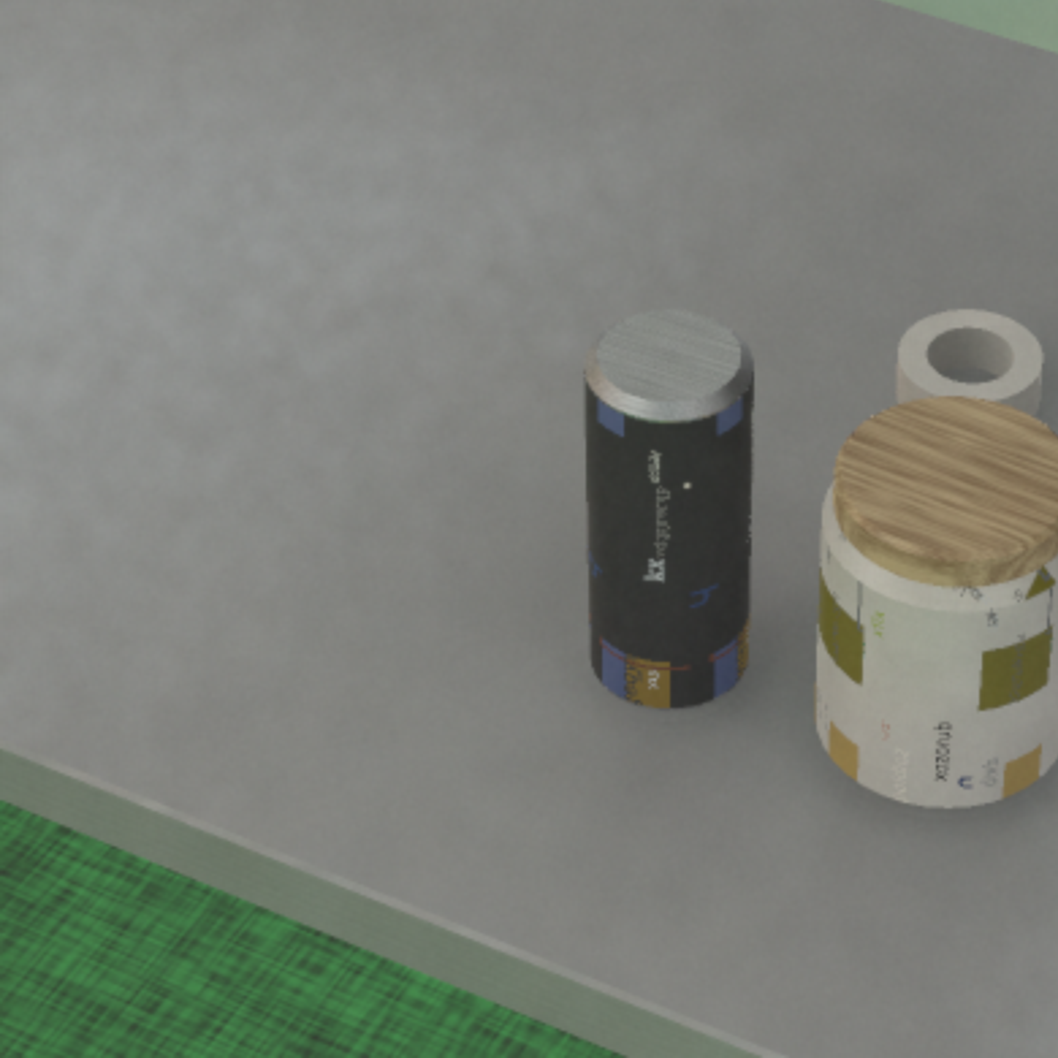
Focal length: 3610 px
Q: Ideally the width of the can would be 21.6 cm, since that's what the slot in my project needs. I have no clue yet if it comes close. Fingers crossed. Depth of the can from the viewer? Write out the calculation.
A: Actual span ≈ 5.2 cm
Endpoints: (587, 510), (750, 510)
Span in the image = 750 - 587 = 163 px
Distance = focal length × actual span / span in the image = 3610 × 5.2 / 163 = 115.2 cm
